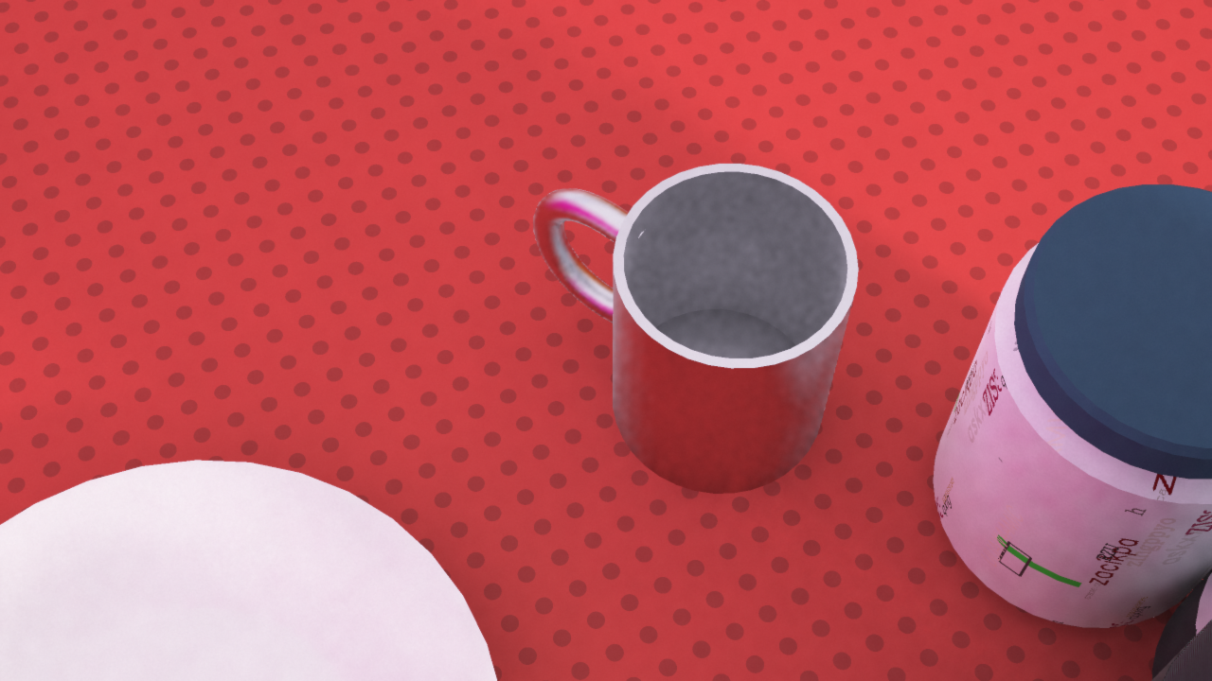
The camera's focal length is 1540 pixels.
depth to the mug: 51.6 centimeters
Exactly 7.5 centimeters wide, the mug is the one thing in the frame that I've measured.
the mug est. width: 7.5 centimeters
